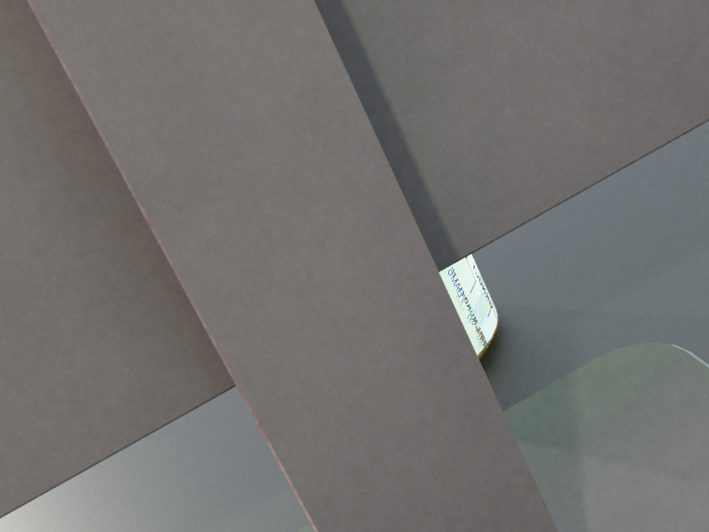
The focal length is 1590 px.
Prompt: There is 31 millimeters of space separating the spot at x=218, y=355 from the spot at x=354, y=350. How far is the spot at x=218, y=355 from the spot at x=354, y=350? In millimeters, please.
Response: 31 millimeters

